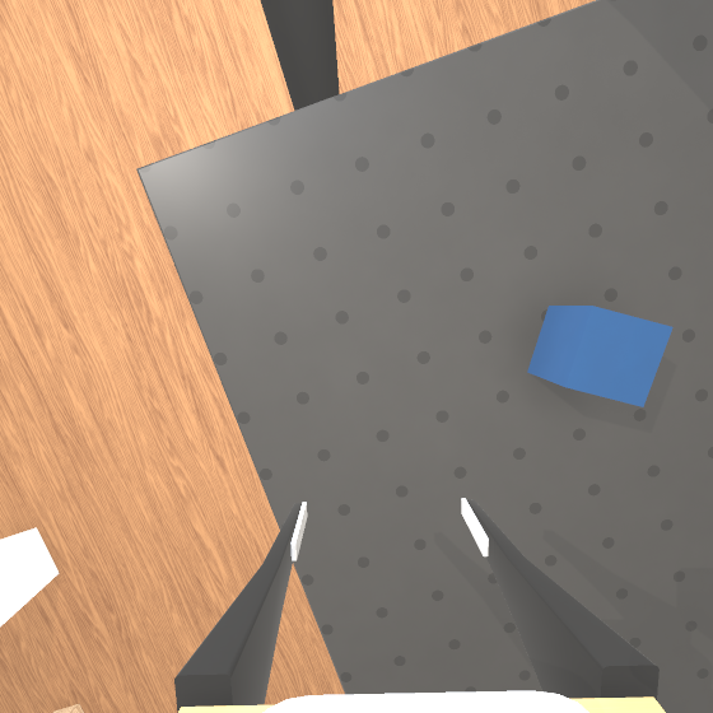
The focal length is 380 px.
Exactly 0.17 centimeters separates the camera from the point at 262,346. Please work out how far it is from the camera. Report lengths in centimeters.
0.17 centimeters can't be right. It looks like about 28.5 centimeters.
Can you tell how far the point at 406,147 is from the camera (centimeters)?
26.6 centimeters, roughly.
